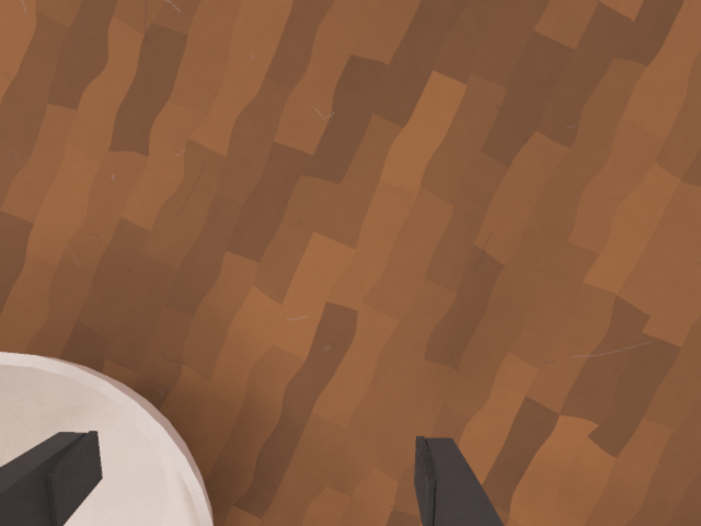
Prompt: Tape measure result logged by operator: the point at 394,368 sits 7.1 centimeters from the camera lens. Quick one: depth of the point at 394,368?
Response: 7.1 centimeters.

